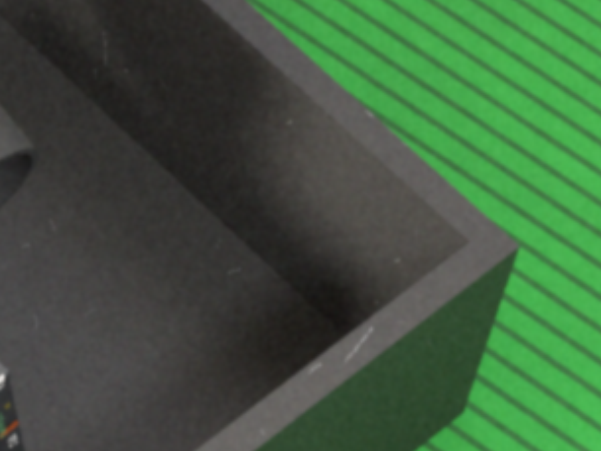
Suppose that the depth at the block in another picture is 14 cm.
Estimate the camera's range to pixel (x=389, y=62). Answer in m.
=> 1.58 m.
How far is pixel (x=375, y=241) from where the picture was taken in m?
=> 1.44 m.
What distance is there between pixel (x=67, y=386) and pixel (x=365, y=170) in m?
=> 0.15 m.
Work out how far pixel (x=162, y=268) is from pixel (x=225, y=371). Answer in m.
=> 0.05 m.
